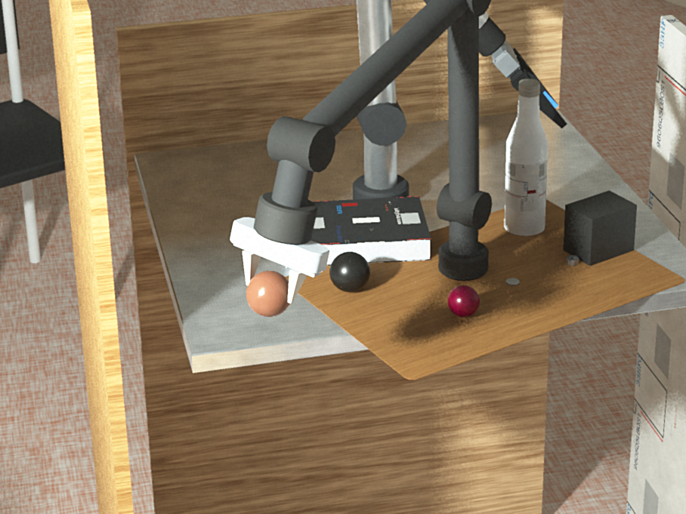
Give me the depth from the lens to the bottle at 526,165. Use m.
2.37m
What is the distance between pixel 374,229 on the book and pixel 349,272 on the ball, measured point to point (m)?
0.15m
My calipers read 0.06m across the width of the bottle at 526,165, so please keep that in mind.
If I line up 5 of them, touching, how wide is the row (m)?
0.3m
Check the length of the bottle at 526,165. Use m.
0.24m
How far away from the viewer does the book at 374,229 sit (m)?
2.43m
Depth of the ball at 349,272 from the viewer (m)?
2.29m
